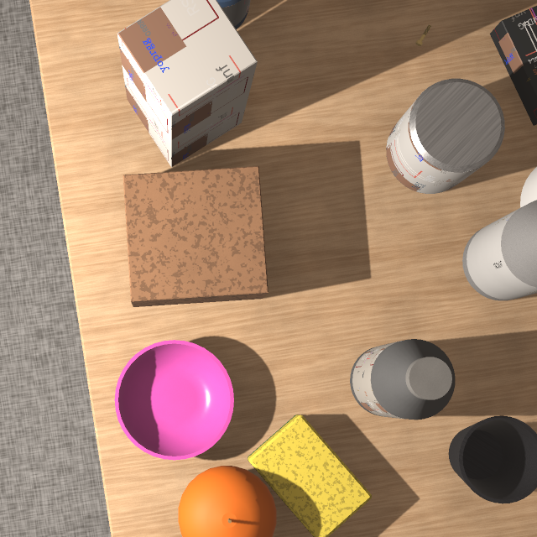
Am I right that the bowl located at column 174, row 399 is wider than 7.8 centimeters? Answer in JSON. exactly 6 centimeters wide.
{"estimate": false}
